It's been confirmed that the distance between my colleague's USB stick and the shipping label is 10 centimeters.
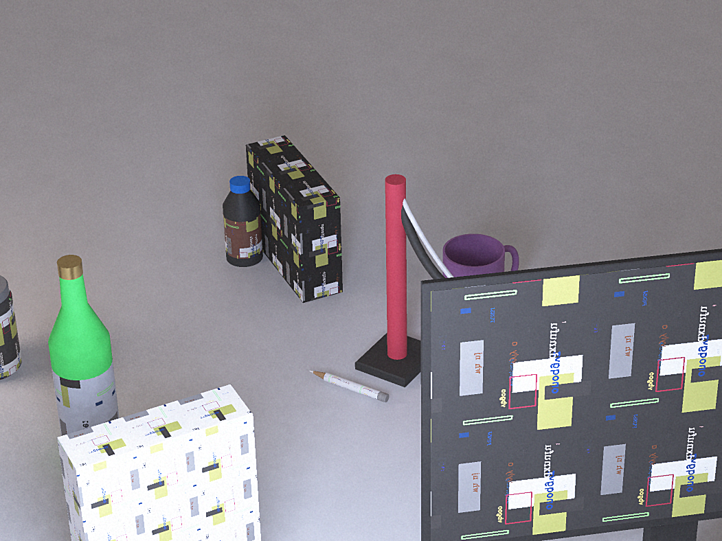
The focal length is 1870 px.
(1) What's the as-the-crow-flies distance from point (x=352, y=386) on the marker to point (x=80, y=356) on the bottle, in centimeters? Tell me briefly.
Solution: Close to 41 centimeters.
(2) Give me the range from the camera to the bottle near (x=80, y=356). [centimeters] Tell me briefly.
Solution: 230 centimeters from the camera.
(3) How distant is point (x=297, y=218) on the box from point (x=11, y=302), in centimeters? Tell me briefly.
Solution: Somewhere around 41 centimeters.
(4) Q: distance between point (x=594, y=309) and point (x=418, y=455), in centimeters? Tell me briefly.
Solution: About 57 centimeters, straight-line.
